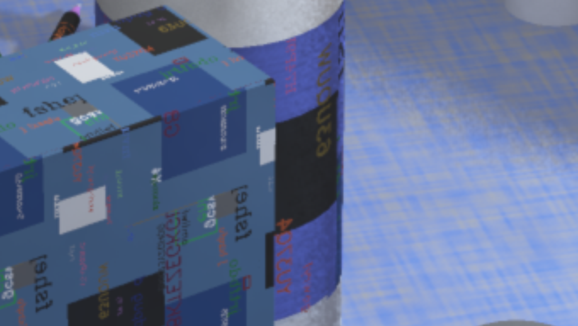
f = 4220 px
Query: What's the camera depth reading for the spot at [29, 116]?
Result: 1.29 metres
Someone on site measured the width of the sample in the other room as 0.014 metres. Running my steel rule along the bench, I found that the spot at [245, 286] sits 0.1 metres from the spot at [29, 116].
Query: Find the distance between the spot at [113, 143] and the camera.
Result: 1.29 metres
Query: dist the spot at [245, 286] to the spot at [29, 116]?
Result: 0.1 metres
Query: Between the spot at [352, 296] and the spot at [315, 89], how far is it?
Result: 0.15 metres
